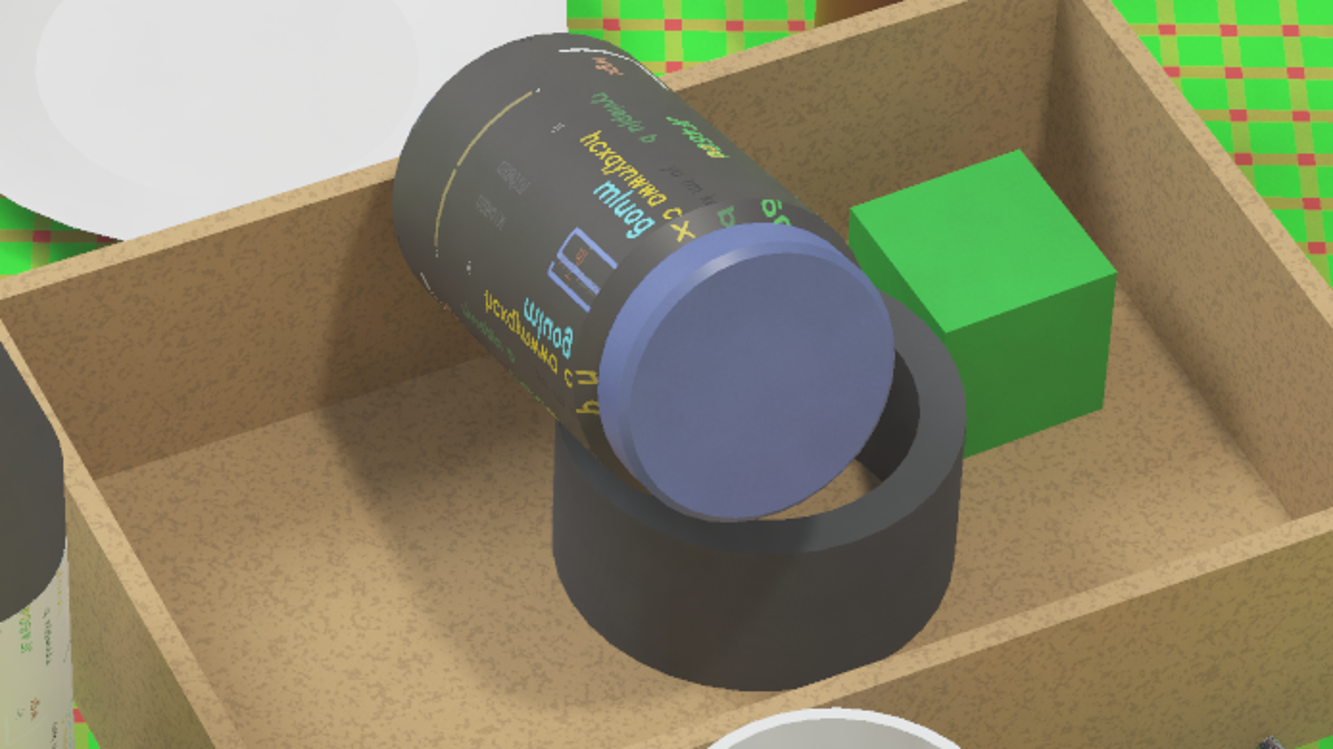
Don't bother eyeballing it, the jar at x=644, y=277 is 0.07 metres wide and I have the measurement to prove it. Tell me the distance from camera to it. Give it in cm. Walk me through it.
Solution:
Real span ≈ 7.0 cm, as given
Opposite edges: (538, 398), (748, 156)
Apparent span = √((748 - 538)² + (398 - 156)²) = 320 px
Focal length ≈ 7180 px
Depth = focal length × real span / apparent span = 7180 × 7.0 / 320 = 157.1 cm
